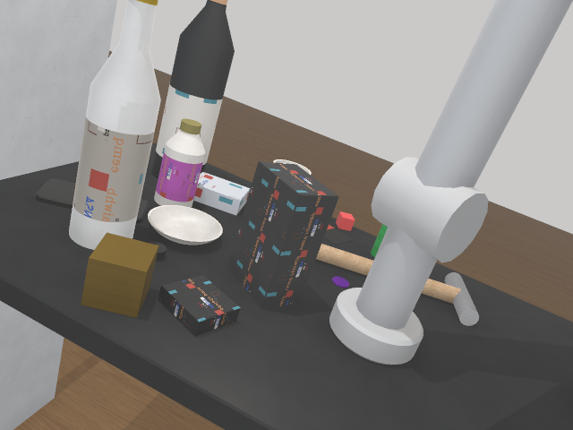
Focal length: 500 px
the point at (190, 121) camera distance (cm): 73.6
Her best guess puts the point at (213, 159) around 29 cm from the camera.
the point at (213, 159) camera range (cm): 354.3
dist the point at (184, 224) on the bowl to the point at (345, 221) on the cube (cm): 29.9
